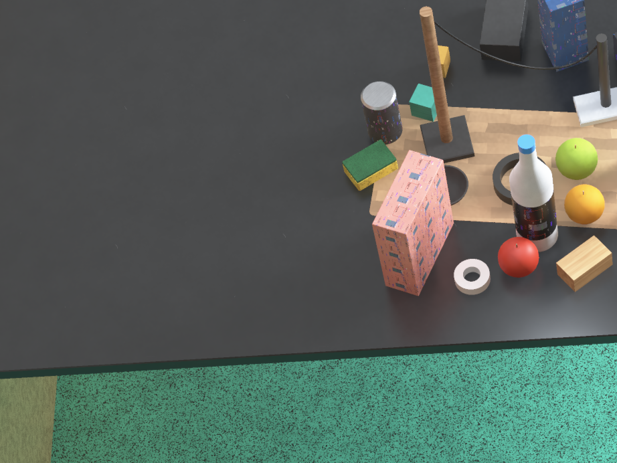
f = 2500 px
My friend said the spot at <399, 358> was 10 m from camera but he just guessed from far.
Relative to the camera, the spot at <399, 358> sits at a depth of 5.56 m.
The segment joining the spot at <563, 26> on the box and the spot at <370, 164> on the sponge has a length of 0.44 m.
